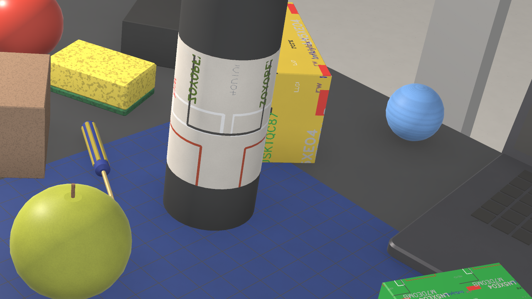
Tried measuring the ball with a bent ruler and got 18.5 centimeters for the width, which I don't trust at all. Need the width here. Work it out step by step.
Distance from the camera ≈ 82.8 cm
Endpoints: (385, 112), (444, 112)
Apparent span = 444 − 385 = 59 px
Focal length ≈ 850 px
Real span = distance from the camera × apparent span / focal length = 82.8 × 59 / 850 = 5.7 cm
